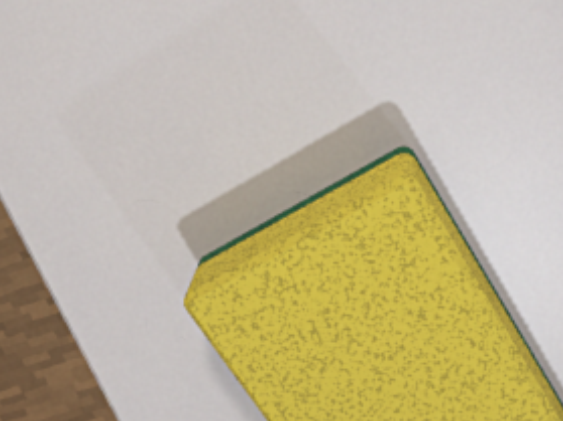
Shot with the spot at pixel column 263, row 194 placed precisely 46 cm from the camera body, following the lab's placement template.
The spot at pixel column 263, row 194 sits 46 cm from the camera.
